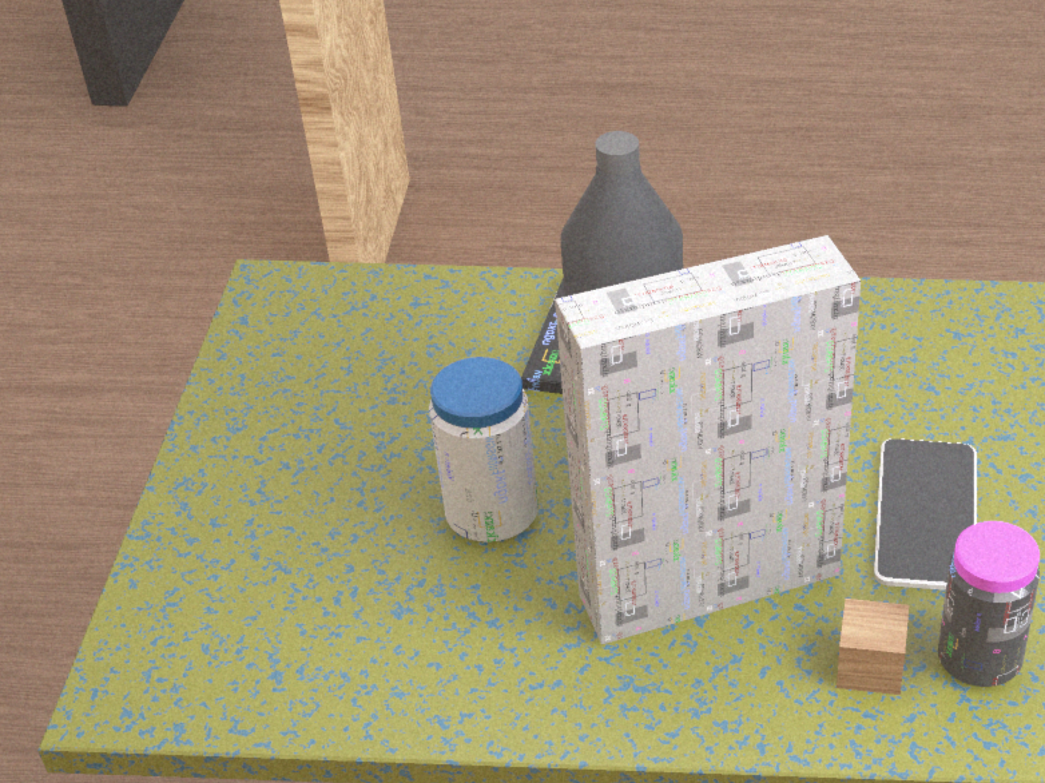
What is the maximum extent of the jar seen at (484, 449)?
143 mm.
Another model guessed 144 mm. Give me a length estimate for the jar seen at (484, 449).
143 mm.
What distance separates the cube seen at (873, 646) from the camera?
1212 mm.
